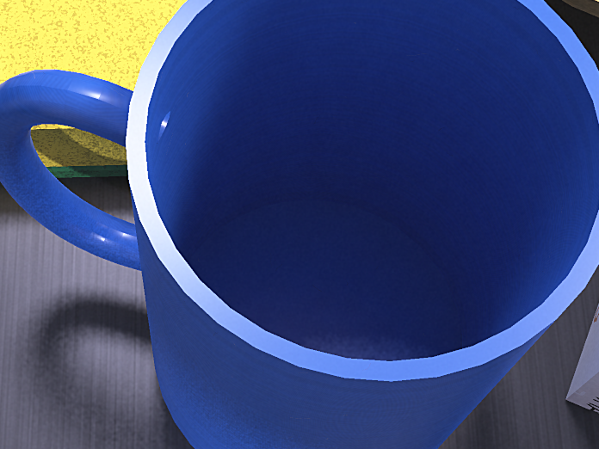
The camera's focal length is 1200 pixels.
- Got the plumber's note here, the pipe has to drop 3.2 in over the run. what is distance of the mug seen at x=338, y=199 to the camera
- About 12 in.
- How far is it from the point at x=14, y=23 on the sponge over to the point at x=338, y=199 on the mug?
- About 3.6 in.
